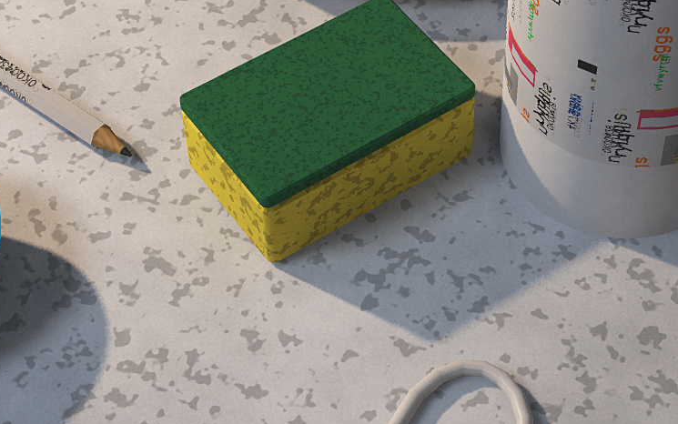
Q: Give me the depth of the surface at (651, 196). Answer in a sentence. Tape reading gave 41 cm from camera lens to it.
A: The surface at (651, 196) has a depth from the camera of 41 cm.
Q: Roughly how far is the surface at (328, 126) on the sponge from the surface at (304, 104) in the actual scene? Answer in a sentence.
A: The segment joining the surface at (328, 126) on the sponge and the surface at (304, 104) has a length of 1 cm.
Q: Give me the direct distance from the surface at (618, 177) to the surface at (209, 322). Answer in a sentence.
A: The straight-line distance between the surface at (618, 177) and the surface at (209, 322) is 10.6 cm.
